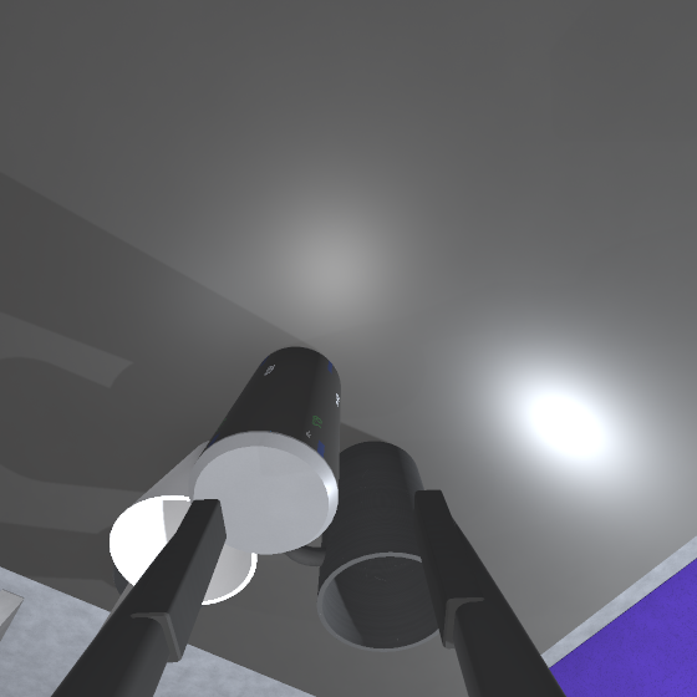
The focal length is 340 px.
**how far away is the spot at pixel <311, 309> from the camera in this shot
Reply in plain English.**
The spot at pixel <311, 309> is at a depth of 0.242 m.

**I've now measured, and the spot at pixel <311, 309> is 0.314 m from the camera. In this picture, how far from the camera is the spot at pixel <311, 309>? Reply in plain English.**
The depth of the spot at pixel <311, 309> is 0.314 m.

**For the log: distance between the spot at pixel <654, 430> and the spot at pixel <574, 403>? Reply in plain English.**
The distance from the spot at pixel <654, 430> to the spot at pixel <574, 403> is 0.098 m.

